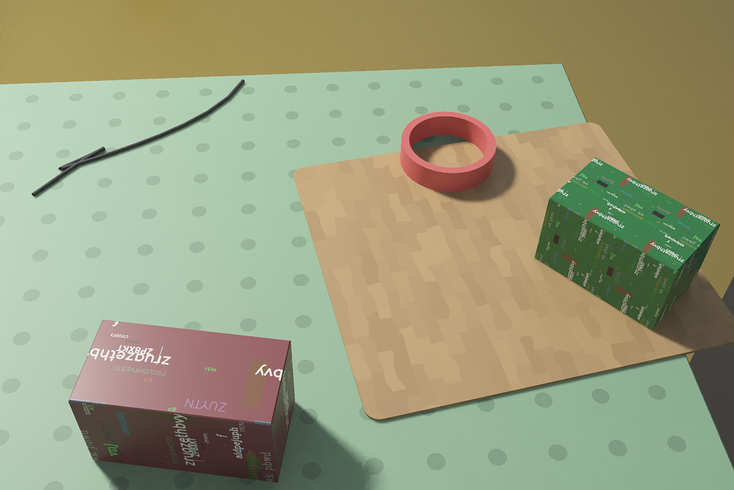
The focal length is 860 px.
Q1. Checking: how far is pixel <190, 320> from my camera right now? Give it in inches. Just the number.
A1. 27.5

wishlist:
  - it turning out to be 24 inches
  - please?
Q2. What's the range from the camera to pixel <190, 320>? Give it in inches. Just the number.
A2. 27.5

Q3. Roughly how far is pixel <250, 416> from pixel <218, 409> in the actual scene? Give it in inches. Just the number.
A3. 0.8

